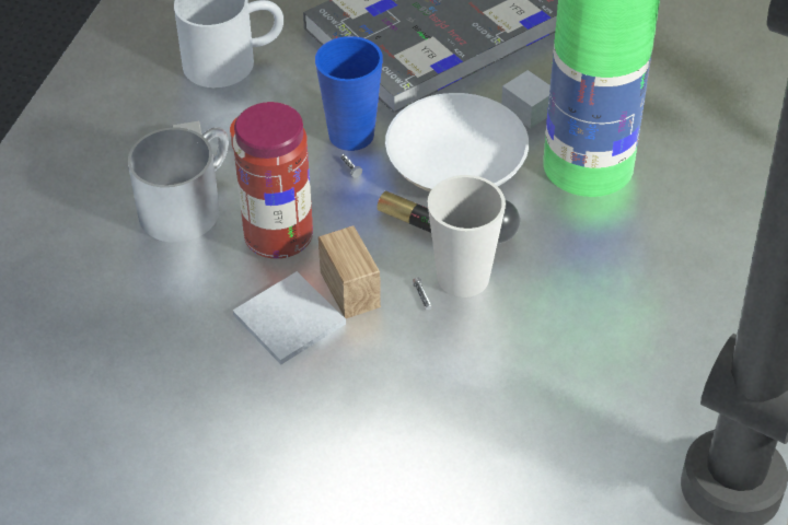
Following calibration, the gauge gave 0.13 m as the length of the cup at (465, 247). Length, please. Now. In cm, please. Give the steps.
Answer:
Physical size = 13.0 cm (given)
So the length is 13.0 cm.
